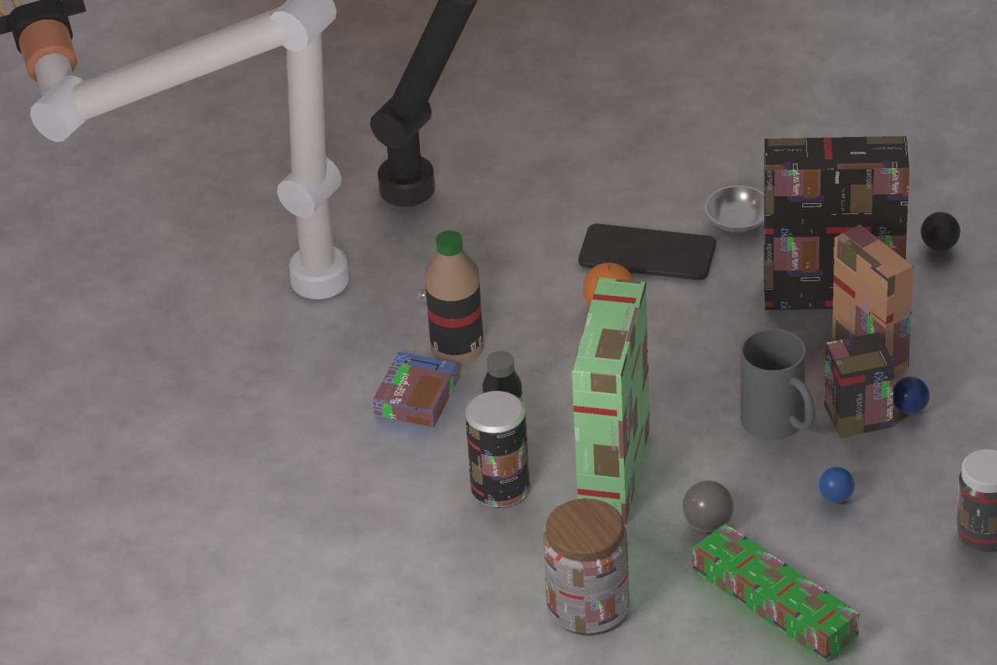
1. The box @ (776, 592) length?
About 0.2 metres.
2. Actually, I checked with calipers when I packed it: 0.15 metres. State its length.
0.15 metres.
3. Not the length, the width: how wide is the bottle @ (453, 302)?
About 0.05 metres.
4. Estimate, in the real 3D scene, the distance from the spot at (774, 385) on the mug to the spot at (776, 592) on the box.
About 0.21 metres.
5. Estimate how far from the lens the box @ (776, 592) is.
About 2.69 metres.
